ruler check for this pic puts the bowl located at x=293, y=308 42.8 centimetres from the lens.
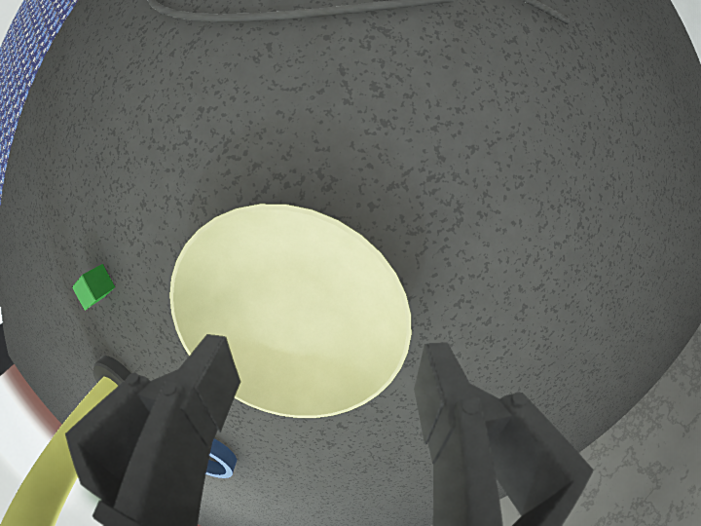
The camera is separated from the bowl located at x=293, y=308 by 42.8 centimetres.
